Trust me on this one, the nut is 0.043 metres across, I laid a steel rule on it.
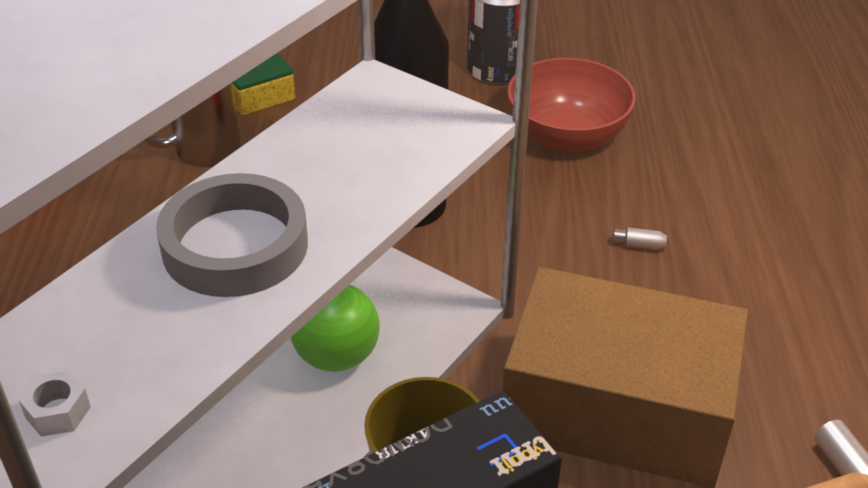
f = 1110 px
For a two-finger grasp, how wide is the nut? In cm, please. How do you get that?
True size ≈ 4.3 cm (as stated)
There's nothing to calculate: the width is 4.3 cm.
